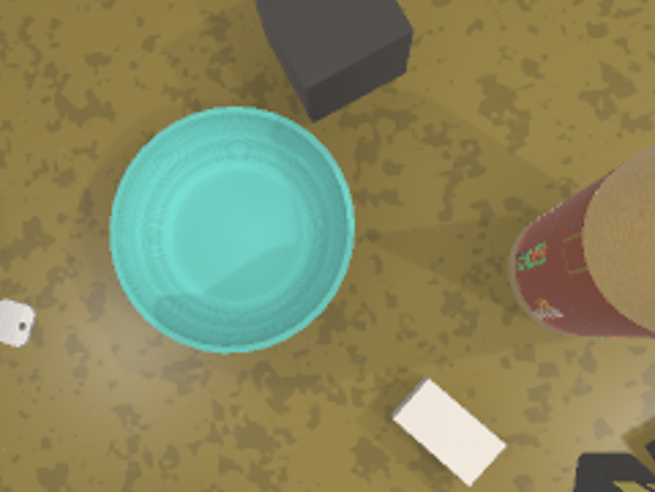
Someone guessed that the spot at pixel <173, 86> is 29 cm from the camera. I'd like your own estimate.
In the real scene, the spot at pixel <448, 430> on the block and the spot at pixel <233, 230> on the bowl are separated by 13 cm, point to point.
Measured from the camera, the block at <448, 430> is 32 cm away.
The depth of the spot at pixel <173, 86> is 36 cm.
